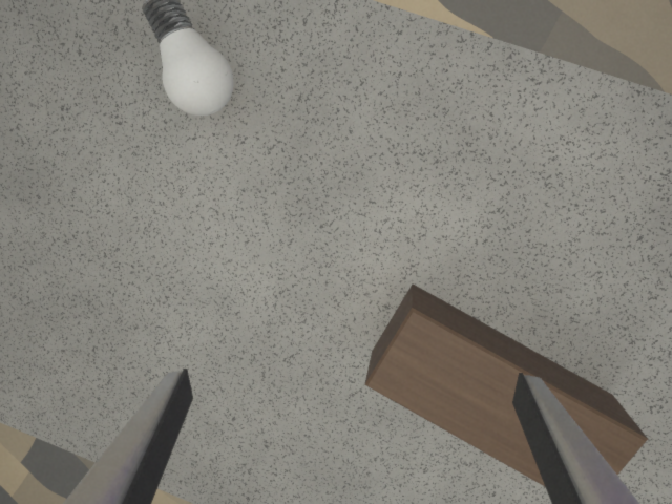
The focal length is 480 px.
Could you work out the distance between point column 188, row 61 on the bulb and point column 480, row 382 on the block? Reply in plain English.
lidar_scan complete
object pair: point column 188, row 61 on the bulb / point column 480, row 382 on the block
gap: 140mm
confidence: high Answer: Straight-line distance, point column 188, row 61 on the bulb to point column 480, row 382 on the block: 140mm.
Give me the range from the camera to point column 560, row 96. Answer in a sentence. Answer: The distance between the lens and point column 560, row 96 is 159mm.
